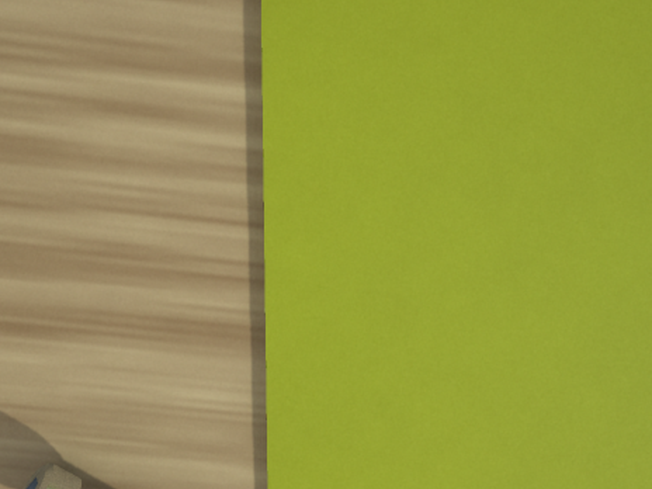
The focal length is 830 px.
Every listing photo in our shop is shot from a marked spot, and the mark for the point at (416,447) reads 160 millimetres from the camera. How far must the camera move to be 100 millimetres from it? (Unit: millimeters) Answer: 60
